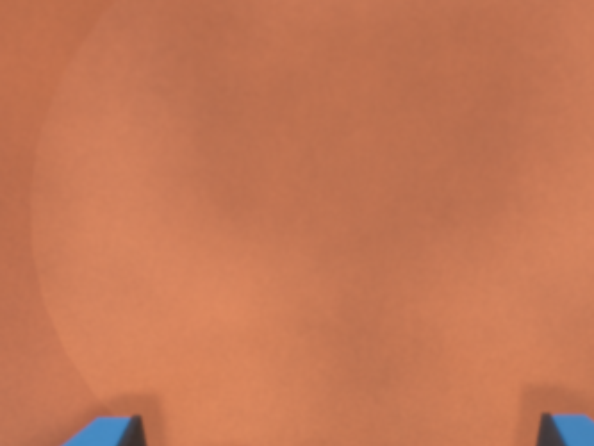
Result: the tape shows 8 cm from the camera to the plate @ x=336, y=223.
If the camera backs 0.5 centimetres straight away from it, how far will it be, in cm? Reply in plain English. It works out to 8.5 centimetres.
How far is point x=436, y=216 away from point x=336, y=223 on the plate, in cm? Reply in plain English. I get 1.4 centimetres.
